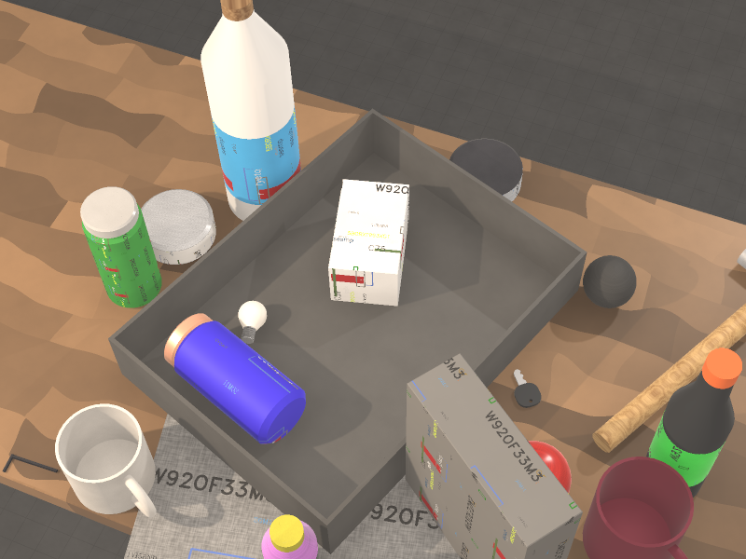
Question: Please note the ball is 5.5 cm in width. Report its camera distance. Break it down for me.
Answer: True size = 5.5 cm (as stated)
Opposite edges: (583, 281), (636, 281)
Apparent size = 636 − 583 = 53 px
Focal length ≈ 1210 px
Distance from the camera = focal length × true size / apparent size = 1210 × 5.5 / 53 = 125.6 cm
